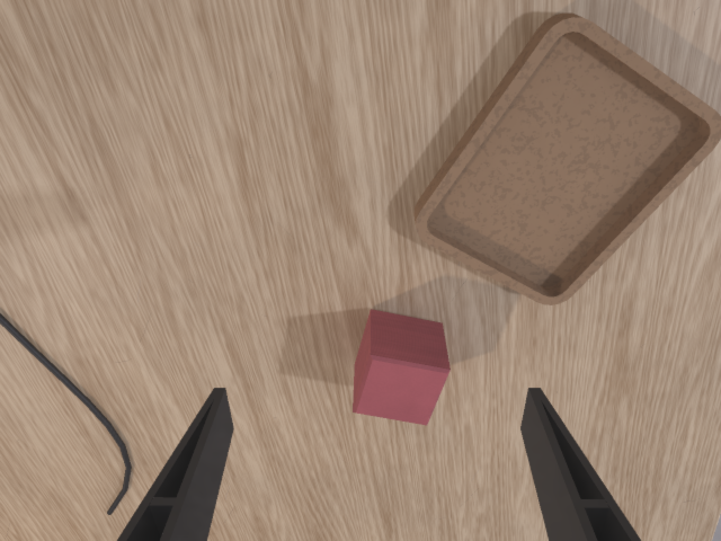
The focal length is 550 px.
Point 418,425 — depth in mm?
308 mm.
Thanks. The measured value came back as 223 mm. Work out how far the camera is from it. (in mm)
223 mm.
